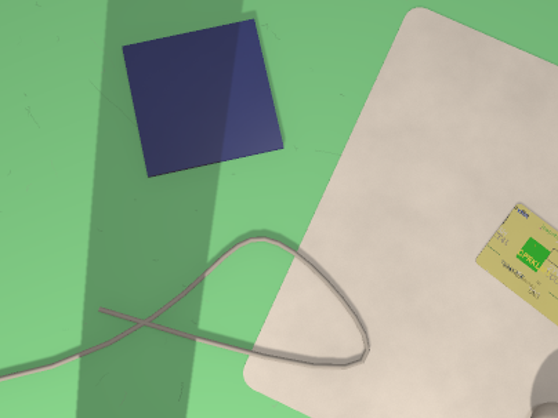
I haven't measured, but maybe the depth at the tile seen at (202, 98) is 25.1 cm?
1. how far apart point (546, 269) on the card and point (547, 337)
They're about 4.7 cm apart.
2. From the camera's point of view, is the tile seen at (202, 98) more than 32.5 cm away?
yes
